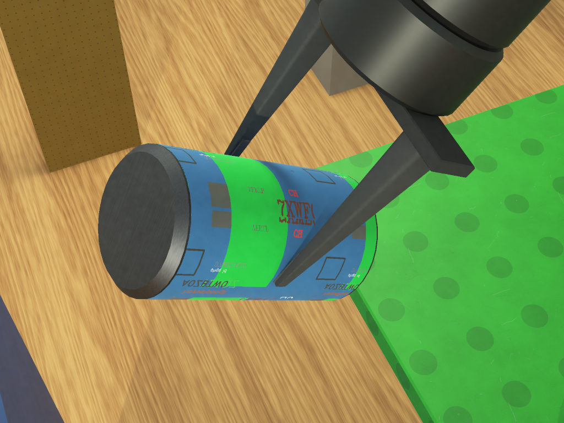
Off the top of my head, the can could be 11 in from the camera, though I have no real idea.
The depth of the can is 13.3 in.
